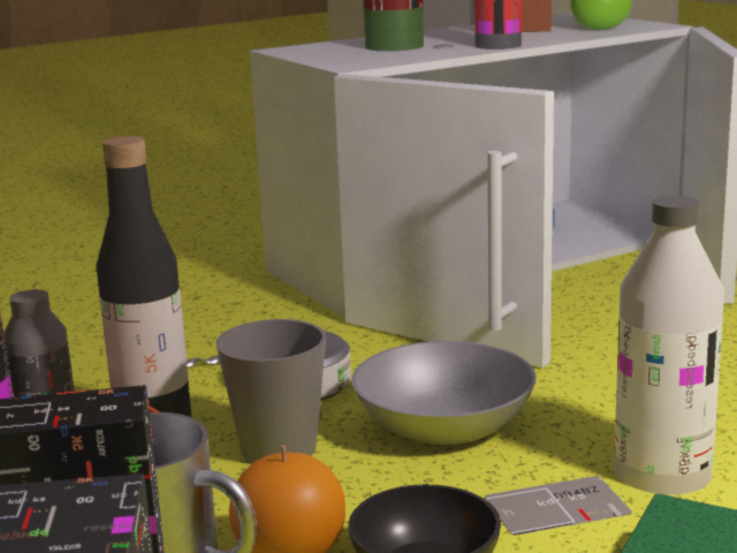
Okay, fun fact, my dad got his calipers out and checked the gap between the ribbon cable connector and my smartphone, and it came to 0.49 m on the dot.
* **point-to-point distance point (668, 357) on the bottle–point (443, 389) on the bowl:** 0.231 m
